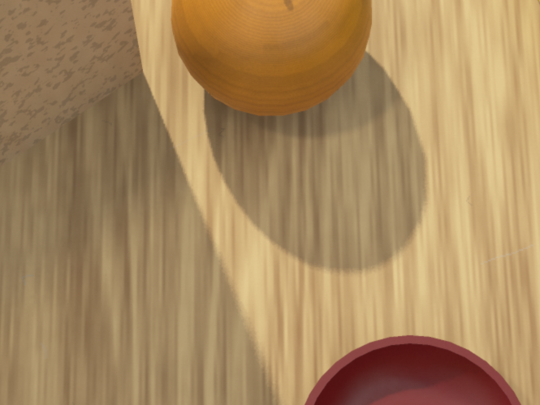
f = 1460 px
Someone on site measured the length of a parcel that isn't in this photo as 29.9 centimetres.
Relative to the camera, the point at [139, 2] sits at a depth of 57.9 centimetres.
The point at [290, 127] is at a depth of 56.3 centimetres.
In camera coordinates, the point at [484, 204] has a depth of 55.3 centimetres.
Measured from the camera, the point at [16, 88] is 51 centimetres away.
